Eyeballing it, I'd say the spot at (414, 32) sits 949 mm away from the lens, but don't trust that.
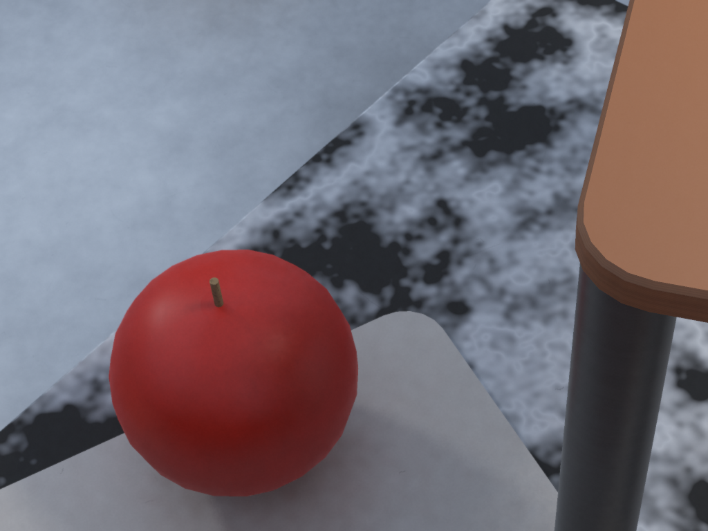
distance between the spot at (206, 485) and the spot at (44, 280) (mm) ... 1179
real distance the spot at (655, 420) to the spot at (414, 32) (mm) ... 1496
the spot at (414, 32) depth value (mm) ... 1755
